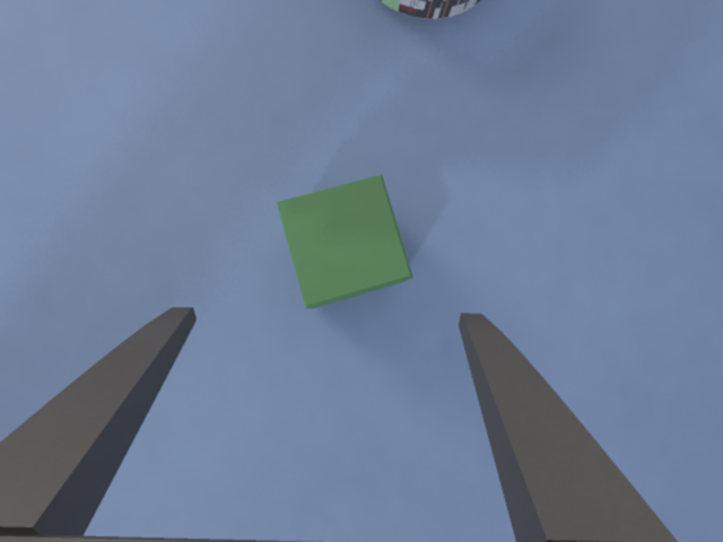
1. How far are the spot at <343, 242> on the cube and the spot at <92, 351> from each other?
~14 cm
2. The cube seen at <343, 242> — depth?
~14.5 cm
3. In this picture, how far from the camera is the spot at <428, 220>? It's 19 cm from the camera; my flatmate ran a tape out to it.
19 cm
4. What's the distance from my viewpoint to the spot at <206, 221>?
~18.5 cm
